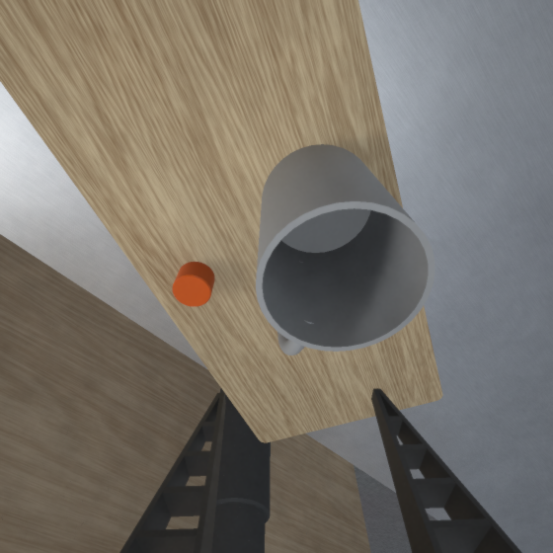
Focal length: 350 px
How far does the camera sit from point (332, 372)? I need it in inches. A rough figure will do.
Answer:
The depth is 13 inches.
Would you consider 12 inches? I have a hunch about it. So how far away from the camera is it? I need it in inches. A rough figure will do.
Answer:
Point (332, 372) sits about 13 inches away.
